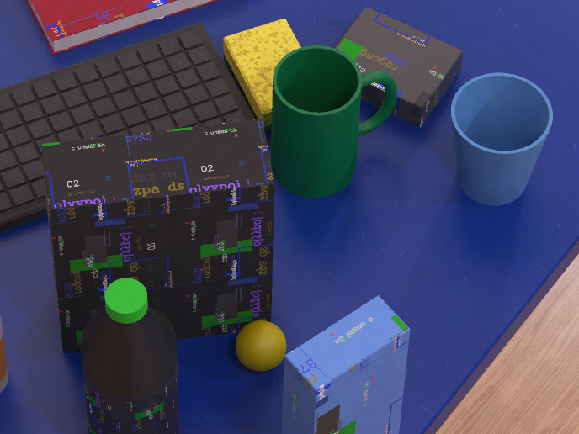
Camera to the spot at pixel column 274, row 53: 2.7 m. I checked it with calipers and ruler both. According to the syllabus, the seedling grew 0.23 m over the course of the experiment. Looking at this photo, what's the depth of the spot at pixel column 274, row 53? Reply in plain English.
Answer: Measured from the camera, the spot at pixel column 274, row 53 is 2.7 m away.
